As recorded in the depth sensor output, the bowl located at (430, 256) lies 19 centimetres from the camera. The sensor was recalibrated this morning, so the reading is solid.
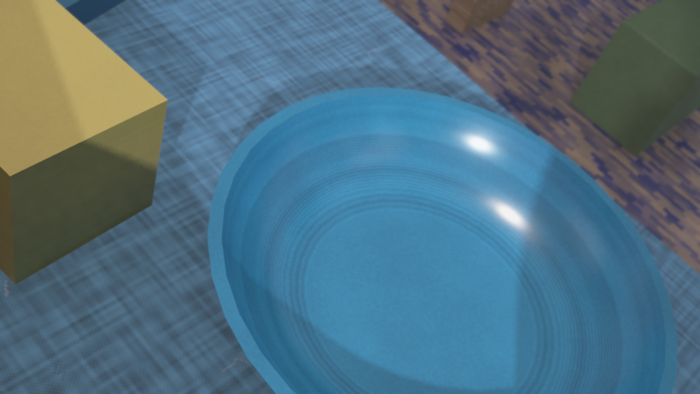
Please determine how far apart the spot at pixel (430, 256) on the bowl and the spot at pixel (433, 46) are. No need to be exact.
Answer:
~158 centimetres
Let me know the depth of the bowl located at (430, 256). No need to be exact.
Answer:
19 centimetres
